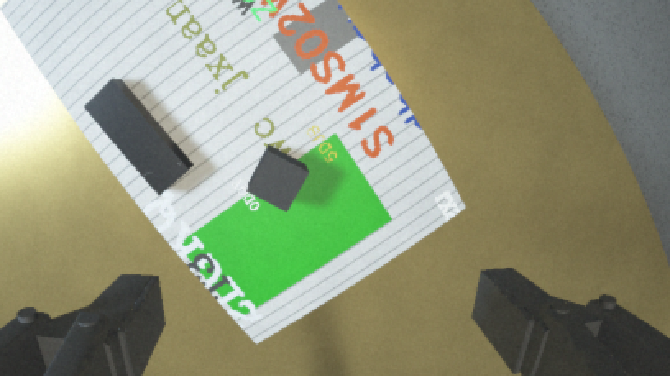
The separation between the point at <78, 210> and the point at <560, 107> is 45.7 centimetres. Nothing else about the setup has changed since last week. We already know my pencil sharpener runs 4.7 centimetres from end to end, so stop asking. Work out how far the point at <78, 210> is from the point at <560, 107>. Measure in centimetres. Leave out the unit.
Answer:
45.7
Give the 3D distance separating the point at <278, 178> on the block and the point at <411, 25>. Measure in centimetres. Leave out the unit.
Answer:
16.6
